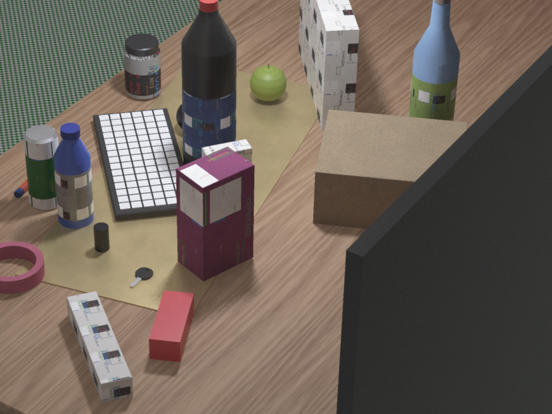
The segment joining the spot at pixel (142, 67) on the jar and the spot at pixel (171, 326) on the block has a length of 0.67 m.
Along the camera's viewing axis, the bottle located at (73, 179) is 2.37 m out.
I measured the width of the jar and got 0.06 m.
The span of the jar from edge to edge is 0.06 m.
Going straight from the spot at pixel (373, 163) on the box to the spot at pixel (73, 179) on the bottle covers 0.45 m.
